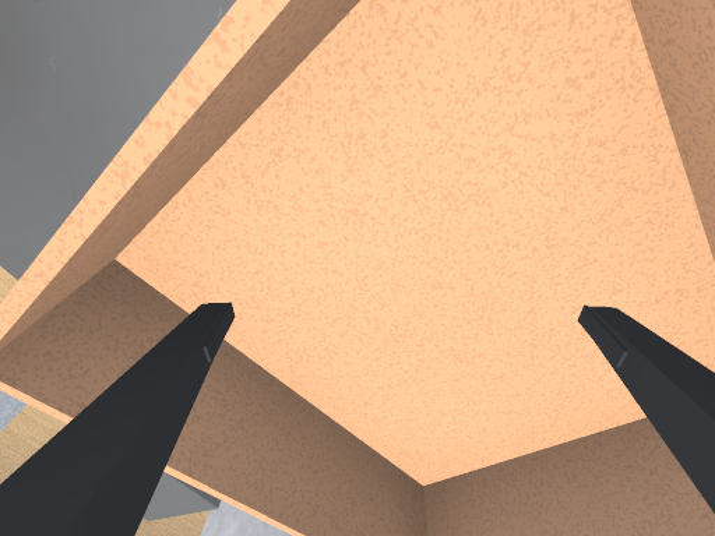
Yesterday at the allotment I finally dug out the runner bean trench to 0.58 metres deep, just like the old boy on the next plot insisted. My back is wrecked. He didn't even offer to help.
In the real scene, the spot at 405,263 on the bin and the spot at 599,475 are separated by 0.14 metres, point to point.
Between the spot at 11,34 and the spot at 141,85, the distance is 0.03 metres.
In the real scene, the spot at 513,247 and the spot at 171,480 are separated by 1.48 metres, point to point.
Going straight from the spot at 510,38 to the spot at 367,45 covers 0.04 metres.
